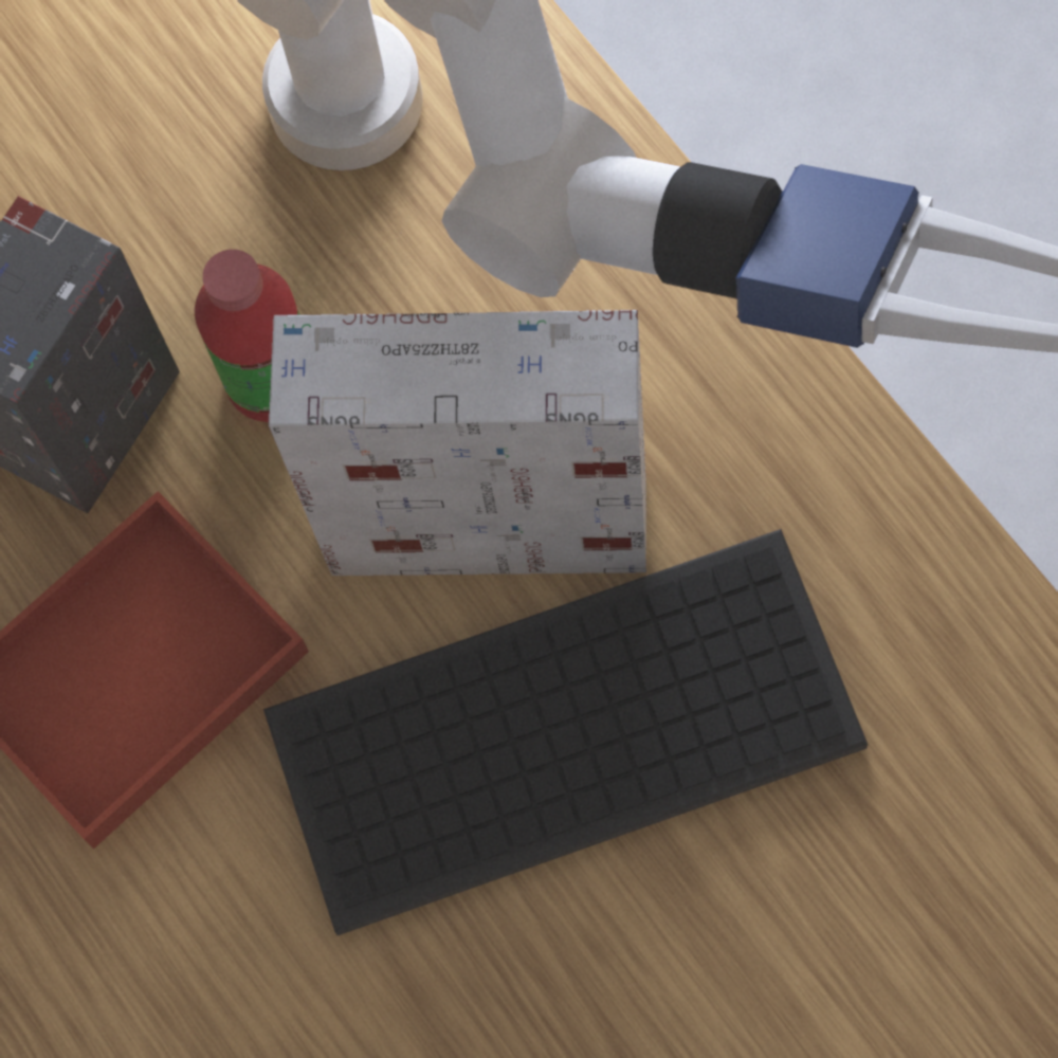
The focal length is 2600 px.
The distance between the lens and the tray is 1.44 m.
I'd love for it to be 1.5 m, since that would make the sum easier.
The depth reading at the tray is 1.44 m.
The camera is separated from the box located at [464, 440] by 1.25 m.
